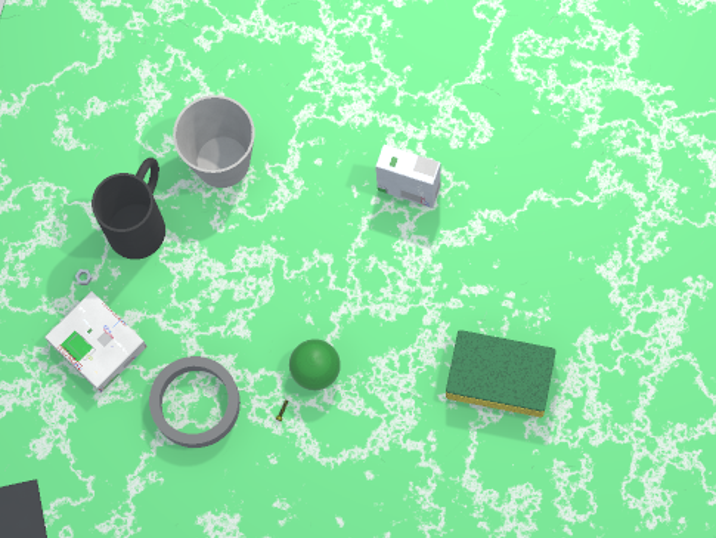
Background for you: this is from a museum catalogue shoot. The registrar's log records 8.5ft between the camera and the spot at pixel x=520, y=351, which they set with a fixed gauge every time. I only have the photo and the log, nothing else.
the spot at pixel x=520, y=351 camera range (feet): 8.5
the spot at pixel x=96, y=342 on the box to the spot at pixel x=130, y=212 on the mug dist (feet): 0.6
